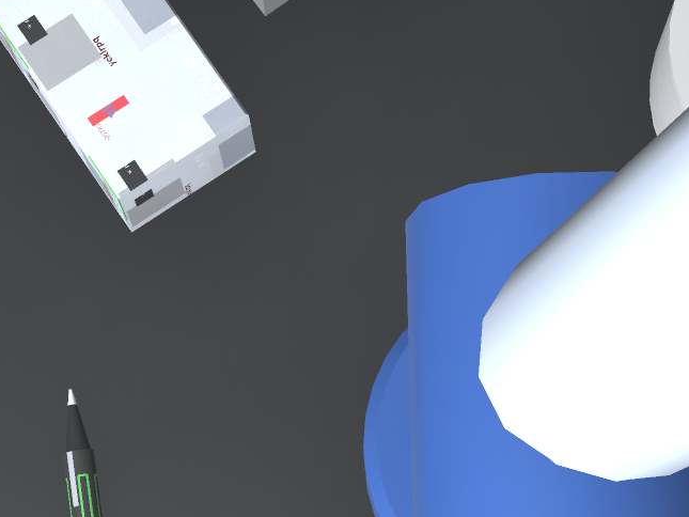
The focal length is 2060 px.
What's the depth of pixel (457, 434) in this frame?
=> 50.3 cm
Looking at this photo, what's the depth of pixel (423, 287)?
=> 52.3 cm
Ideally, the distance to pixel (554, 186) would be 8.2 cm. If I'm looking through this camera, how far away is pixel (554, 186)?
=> 50.5 cm
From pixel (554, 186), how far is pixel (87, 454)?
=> 20.7 cm
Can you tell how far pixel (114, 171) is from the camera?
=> 63.6 cm
